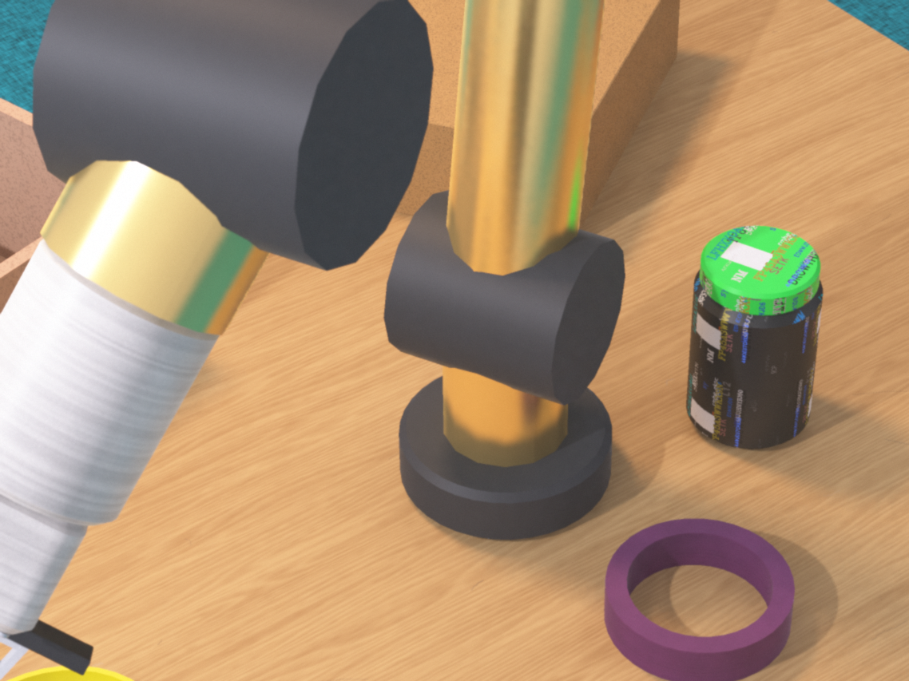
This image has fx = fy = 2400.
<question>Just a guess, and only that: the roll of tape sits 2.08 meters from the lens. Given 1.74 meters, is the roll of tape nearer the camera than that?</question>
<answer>Yes</answer>
